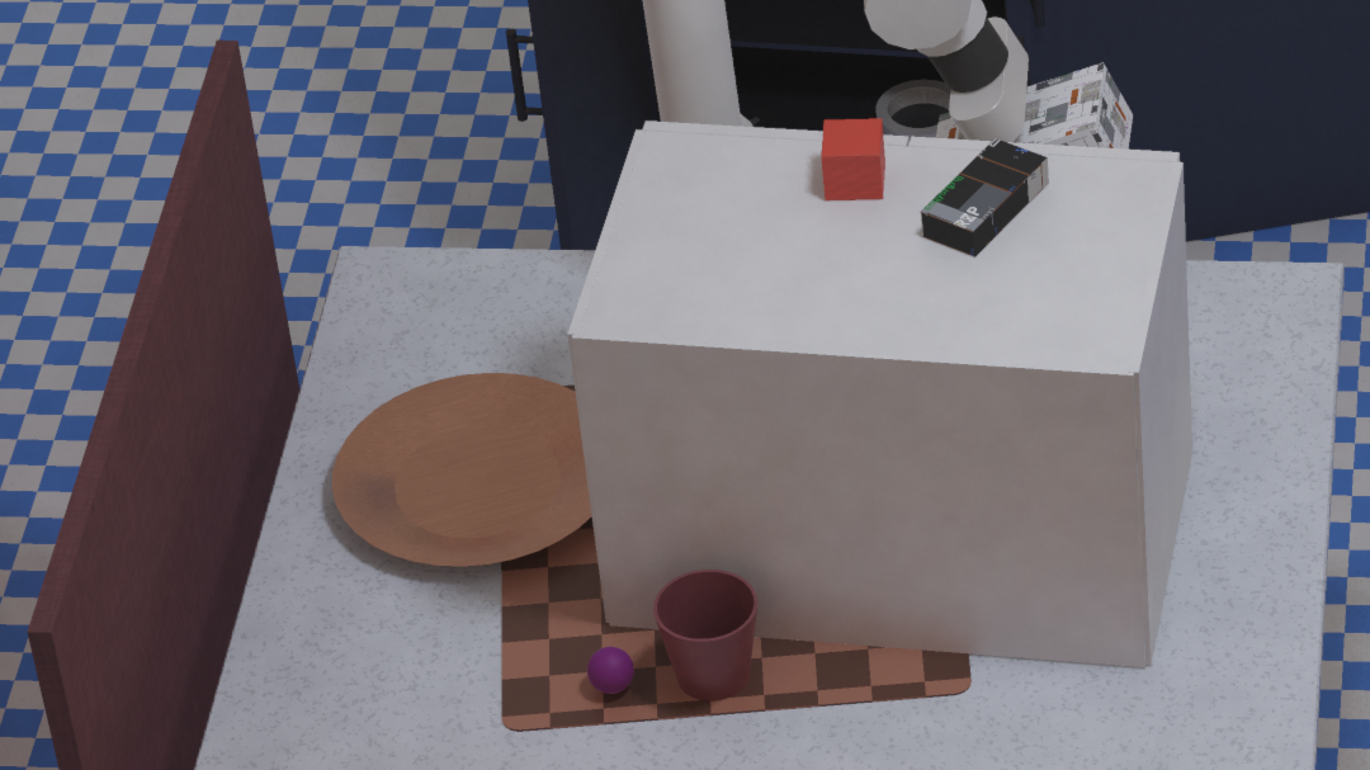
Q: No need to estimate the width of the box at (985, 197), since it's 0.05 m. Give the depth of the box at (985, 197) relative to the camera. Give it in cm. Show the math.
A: Real size ≈ 5.0 cm (as stated)
Endpoints: (960, 172), (1009, 221)
Apparent size = √((1009 − 960)² + (221 − 172)²) = 69 px
Focal length ≈ 5330 px
Distance = focal length × real size ÷ apparent size = 5330 × 5.0 ÷ 69 = 386.2 cm
